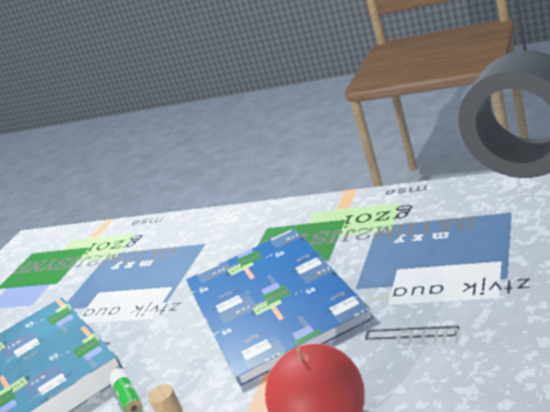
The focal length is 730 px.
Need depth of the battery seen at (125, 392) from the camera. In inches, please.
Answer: It's 28.6 in away.
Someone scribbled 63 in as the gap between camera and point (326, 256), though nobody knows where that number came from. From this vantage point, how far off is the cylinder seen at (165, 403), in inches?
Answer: I'd estimate 27 in.
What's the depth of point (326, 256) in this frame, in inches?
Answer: Point (326, 256) sits about 34 in away.
